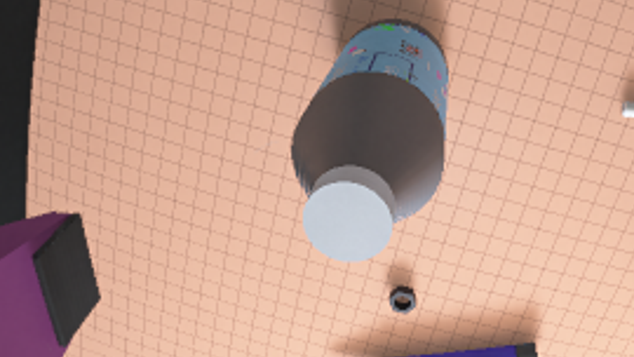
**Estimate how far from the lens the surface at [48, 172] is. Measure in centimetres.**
46.5 cm

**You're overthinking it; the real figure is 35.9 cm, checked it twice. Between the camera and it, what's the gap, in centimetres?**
35.9 cm

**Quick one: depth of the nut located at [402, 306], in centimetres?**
34.6 cm

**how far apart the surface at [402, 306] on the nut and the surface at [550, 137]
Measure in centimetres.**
11.5 cm

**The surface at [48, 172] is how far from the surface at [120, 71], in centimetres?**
7.8 cm

